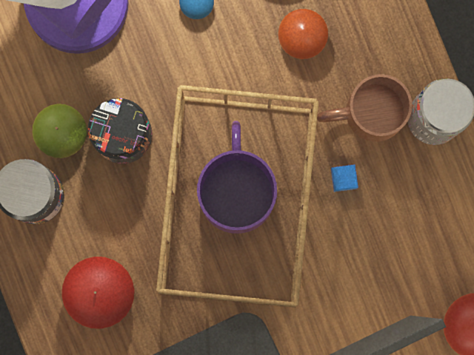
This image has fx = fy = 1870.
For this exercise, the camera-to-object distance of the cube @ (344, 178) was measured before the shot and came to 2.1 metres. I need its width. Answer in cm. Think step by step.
Depth ~ 210.0 cm (as stated)
Edge pixels: (333, 179), (356, 176)
Apparent span = sqrt((356 - 333)**2 + (179 - 176)**2) = 23 px
Real span = depth * apparent span / focal length = 210.0 * 23 / 1870 = 2.6 cm
